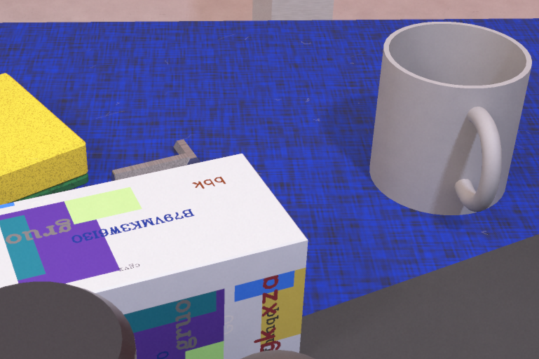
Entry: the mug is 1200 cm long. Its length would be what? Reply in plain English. That 1200 cm doesn't fit this picture. I'd estimate 11.7 cm.
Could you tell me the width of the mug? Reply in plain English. I'd say 7.9 cm.
